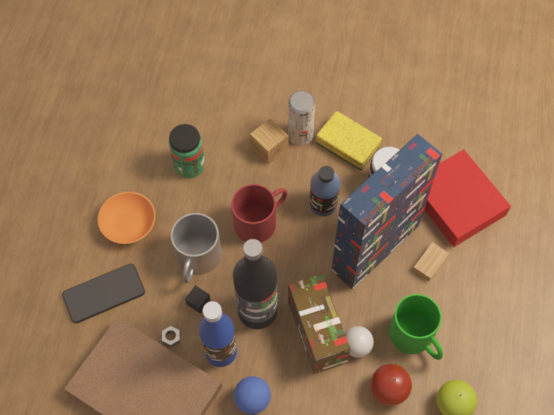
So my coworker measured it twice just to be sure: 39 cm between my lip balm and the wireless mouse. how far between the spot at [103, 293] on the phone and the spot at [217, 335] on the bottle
roughly 31 cm
